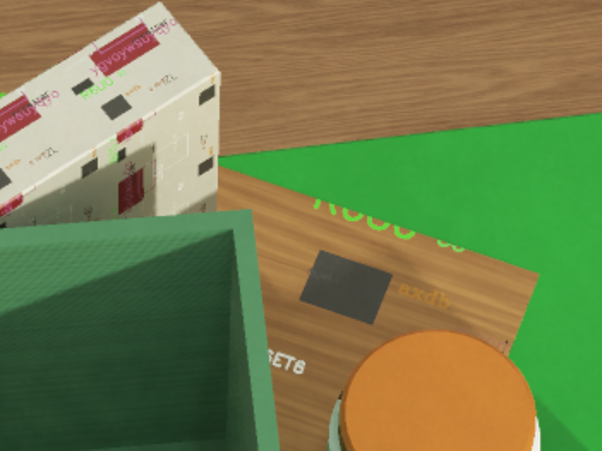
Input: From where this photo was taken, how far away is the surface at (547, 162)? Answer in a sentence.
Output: The surface at (547, 162) sits 1.56 m from the camera.
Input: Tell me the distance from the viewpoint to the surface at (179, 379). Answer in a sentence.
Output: The distance between the lens and the surface at (179, 379) is 1.44 m.
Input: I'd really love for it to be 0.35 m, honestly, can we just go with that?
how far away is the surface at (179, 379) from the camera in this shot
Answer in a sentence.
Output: In camera coordinates, the surface at (179, 379) has a depth of 1.44 m.
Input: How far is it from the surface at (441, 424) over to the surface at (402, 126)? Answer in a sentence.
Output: Going straight from the surface at (441, 424) to the surface at (402, 126) covers 1.29 m.
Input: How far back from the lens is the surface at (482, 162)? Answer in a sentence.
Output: Along the camera's viewing axis, the surface at (482, 162) is 1.55 m out.
